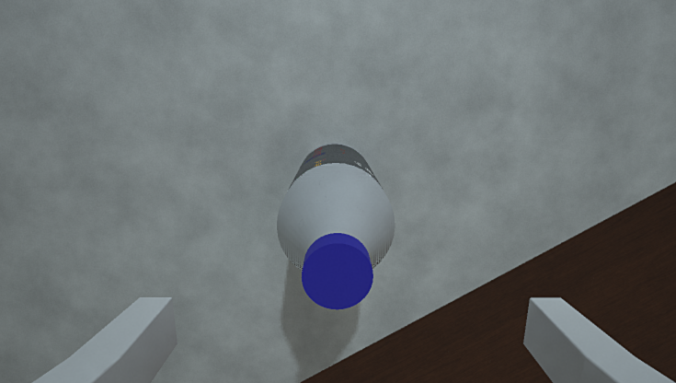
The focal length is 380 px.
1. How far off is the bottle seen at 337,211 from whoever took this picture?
Roughly 187 millimeters
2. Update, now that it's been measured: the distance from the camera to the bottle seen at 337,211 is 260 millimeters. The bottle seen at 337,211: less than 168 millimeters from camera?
No
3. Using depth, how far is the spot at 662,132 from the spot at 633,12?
Roughly 165 millimeters
